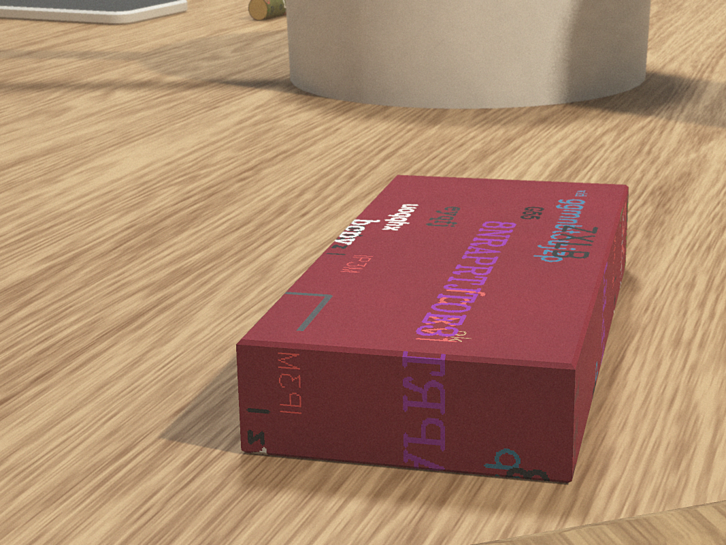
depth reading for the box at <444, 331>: 258 millimeters
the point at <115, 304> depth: 346 millimeters
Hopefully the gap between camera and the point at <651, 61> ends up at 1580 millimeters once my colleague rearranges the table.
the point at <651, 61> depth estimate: 679 millimeters
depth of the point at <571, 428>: 244 millimeters
